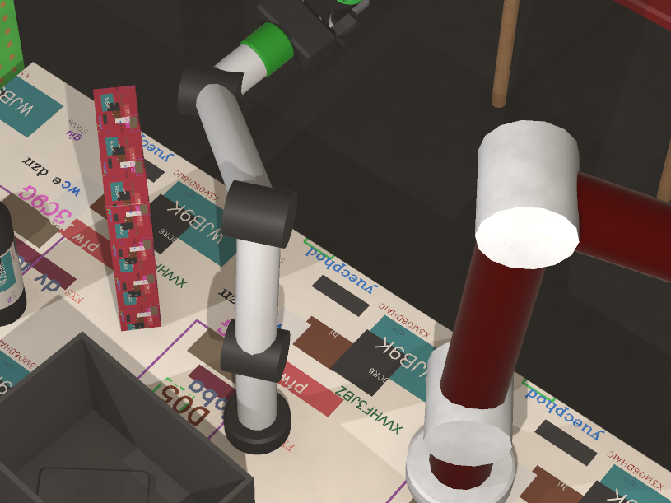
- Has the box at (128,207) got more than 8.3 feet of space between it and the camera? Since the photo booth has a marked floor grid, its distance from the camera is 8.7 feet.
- Yep
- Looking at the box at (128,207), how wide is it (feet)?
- Roughly 0.2 feet
